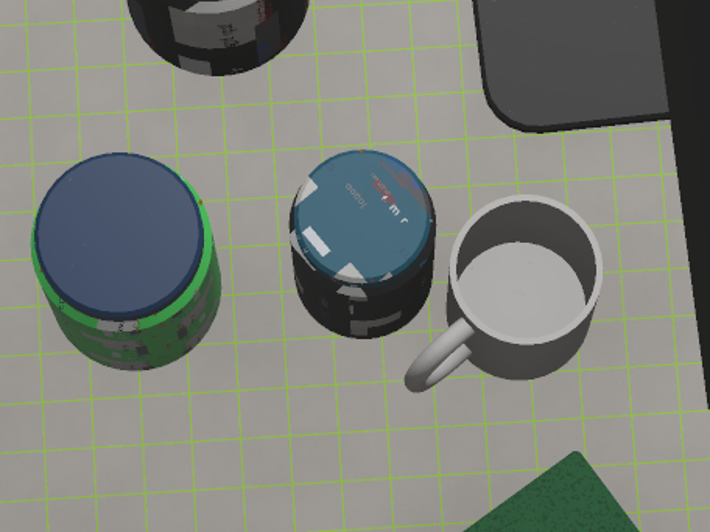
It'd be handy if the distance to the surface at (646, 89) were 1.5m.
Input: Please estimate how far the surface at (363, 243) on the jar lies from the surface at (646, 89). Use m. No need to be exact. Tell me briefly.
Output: It comes to 0.2m.
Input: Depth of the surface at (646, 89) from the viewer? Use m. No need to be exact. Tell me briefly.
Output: 1.8m from the camera.
